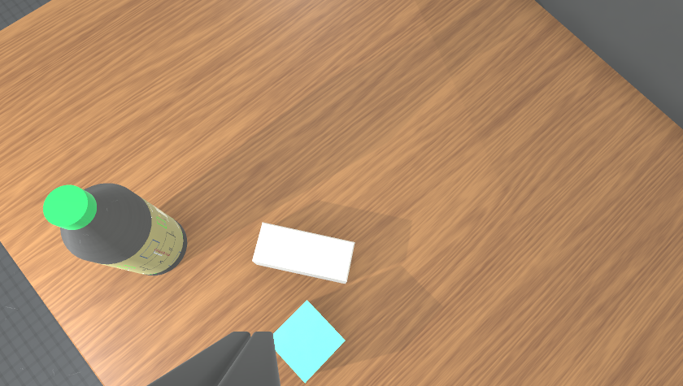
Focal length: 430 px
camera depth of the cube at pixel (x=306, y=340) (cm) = 40
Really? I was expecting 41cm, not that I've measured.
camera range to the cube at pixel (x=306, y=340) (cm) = 40
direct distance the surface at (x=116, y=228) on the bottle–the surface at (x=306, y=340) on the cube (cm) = 19
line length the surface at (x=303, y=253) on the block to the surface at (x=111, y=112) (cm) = 29
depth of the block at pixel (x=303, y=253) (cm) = 44
